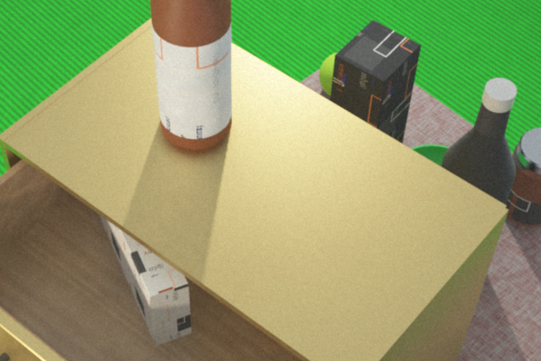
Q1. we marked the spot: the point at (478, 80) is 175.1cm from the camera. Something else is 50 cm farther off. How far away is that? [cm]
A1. 225.1 cm

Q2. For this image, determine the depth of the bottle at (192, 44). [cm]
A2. About 68.1 cm

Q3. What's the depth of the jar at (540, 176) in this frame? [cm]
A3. About 91.9 cm

